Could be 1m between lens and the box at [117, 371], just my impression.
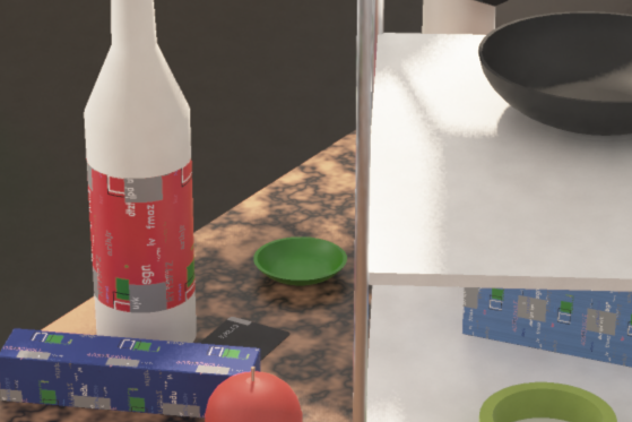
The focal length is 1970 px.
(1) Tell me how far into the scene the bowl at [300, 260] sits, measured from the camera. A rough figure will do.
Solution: Around 1.6m.
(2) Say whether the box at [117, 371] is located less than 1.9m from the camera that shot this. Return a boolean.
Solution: true
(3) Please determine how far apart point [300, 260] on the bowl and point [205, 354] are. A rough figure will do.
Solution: Around 0.2m.
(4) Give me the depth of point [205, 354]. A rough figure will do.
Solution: About 1.4m.
